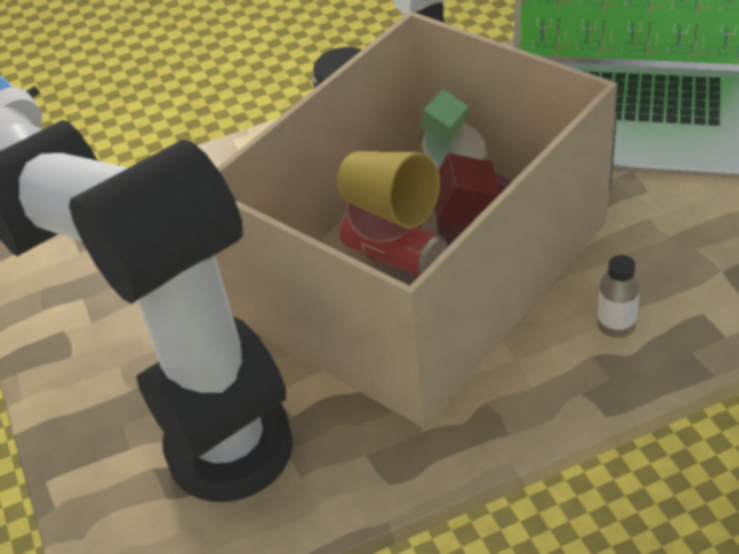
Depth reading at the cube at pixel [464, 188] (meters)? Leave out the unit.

1.37

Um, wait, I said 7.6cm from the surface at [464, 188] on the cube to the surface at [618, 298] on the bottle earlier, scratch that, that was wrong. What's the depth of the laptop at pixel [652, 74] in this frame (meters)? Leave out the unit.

1.676

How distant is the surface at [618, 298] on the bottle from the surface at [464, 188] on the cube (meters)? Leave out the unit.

0.224

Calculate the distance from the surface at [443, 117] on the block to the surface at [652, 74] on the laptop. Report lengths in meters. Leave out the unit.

0.41

